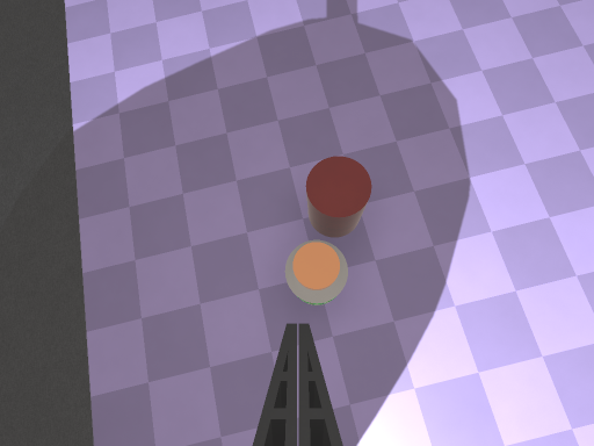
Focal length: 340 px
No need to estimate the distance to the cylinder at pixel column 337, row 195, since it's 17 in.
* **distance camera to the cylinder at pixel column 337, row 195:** 17 in
